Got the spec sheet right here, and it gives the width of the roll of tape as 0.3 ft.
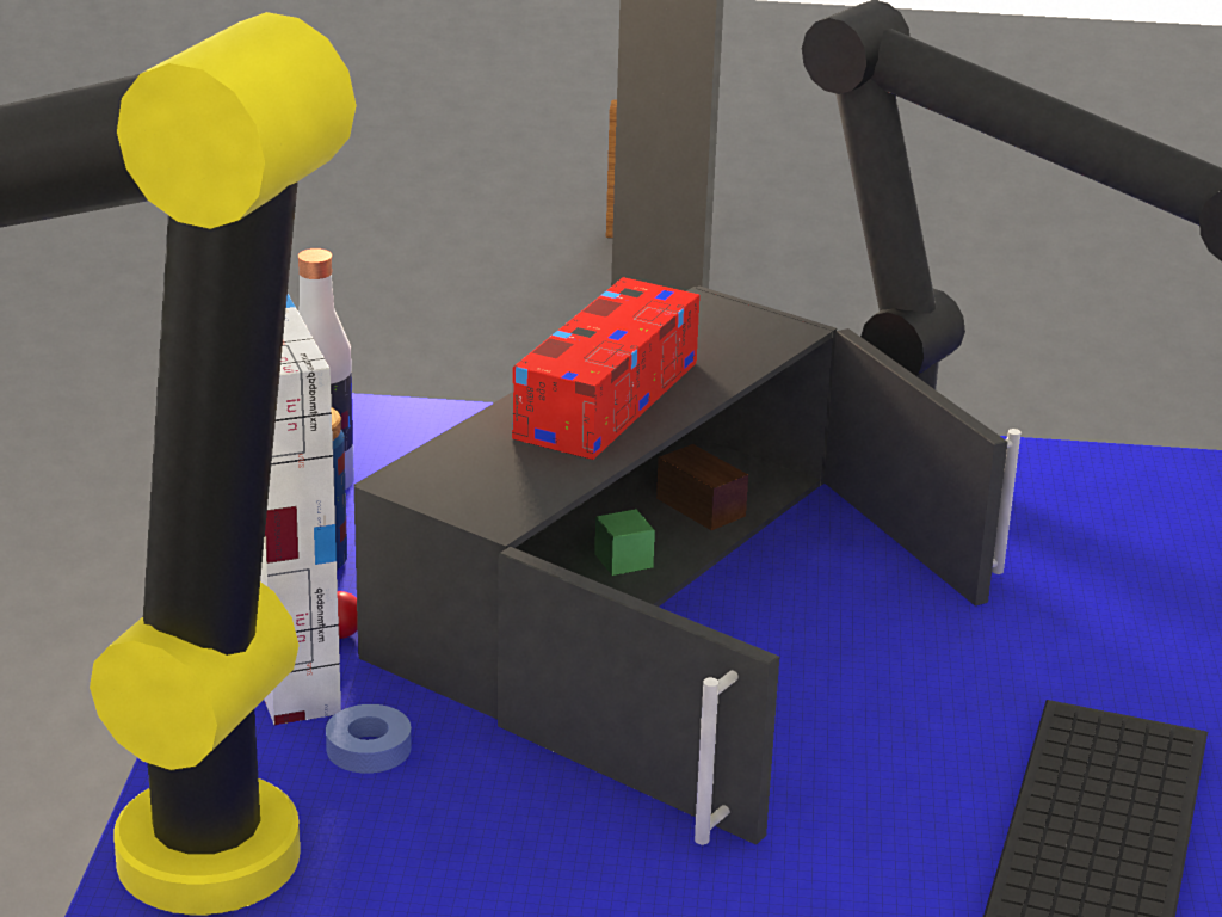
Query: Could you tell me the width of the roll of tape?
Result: 0.3 ft
